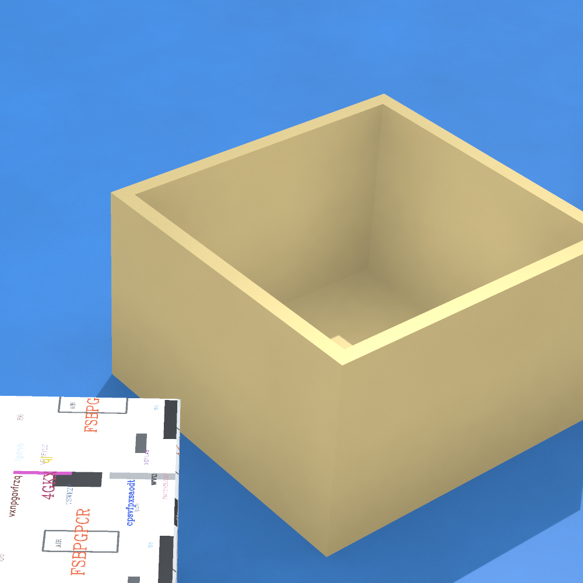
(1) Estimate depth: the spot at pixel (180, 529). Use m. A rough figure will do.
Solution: ~0.53 m
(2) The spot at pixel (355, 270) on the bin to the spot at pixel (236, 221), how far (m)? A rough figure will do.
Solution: ~0.07 m
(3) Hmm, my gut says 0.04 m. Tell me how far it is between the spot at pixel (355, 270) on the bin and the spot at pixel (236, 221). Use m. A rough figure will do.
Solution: ~0.07 m
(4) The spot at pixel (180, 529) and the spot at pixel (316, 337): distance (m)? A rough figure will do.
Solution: ~0.08 m
